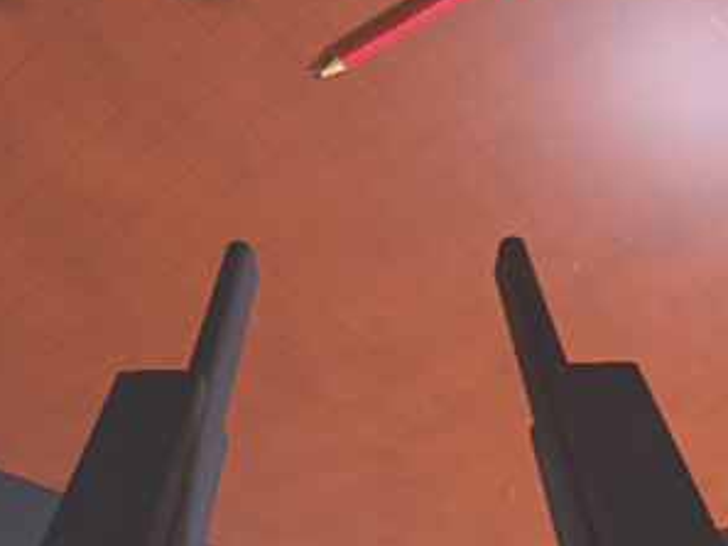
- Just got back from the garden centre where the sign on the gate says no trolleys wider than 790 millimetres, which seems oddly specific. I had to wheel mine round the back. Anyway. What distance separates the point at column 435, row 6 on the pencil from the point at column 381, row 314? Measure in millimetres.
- 221 millimetres
